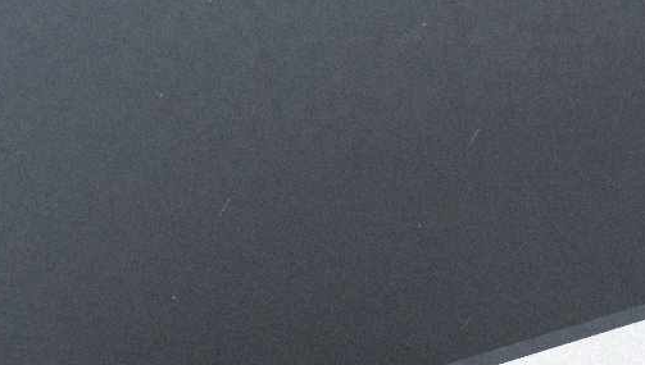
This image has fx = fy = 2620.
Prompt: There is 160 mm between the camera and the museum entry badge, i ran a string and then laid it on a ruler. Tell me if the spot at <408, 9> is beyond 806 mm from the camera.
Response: Yes

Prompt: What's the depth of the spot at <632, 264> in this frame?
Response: The spot at <632, 264> sits about 1117 mm away.

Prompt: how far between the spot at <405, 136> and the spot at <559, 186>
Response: They're about 86 mm apart.

